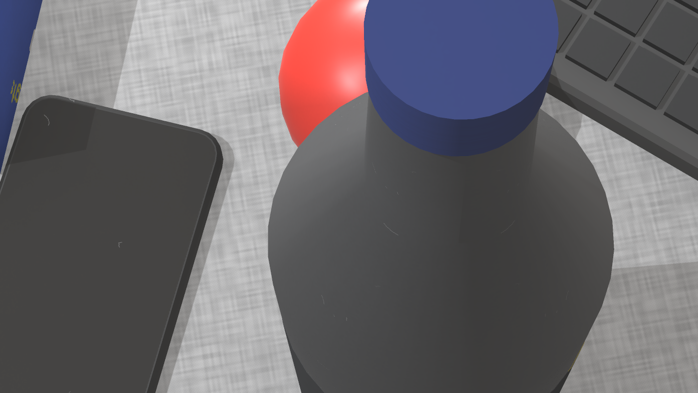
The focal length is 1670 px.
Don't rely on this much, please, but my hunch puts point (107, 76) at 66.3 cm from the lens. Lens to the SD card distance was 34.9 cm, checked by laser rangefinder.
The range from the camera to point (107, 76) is 58.1 cm.
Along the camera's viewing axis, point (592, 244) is 35.1 cm out.
